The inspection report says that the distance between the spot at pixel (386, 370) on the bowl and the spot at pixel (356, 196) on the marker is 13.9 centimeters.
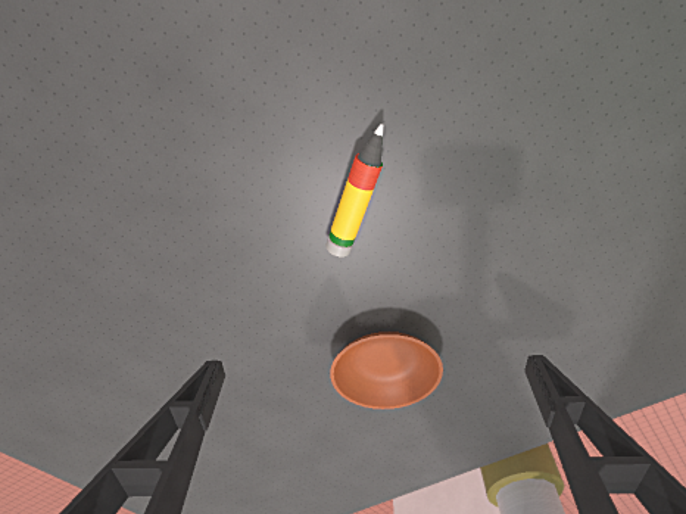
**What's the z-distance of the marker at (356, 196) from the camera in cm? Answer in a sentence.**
The marker at (356, 196) is at a depth of 20.8 centimeters.

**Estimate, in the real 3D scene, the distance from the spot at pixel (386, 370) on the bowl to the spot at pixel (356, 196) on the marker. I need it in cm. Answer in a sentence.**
The spot at pixel (386, 370) on the bowl and the spot at pixel (356, 196) on the marker are 13.9 centimeters apart.

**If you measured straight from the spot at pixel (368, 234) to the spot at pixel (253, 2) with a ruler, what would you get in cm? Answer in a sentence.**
Measured in 3D, the distance from the spot at pixel (368, 234) to the spot at pixel (253, 2) is 11.9 centimeters.

